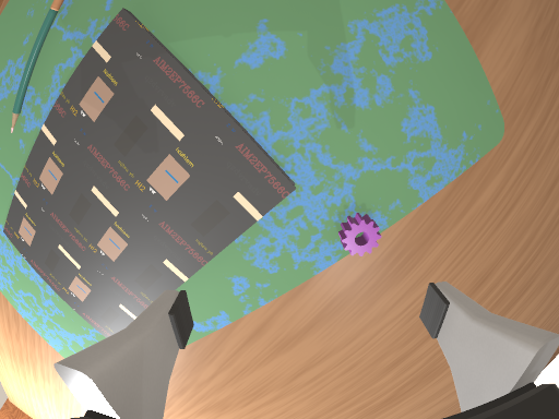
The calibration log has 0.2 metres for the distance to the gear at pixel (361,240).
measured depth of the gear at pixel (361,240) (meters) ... 0.2
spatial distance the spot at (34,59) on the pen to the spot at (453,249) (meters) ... 0.405
